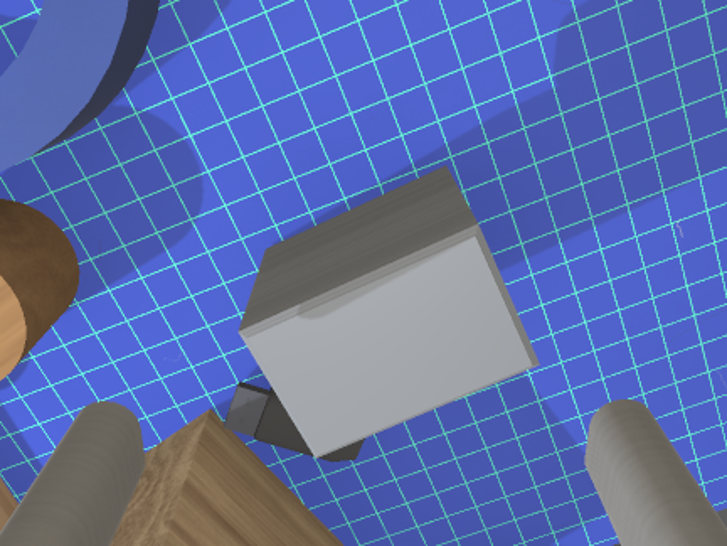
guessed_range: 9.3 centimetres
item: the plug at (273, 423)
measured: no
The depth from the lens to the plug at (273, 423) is 19 centimetres.
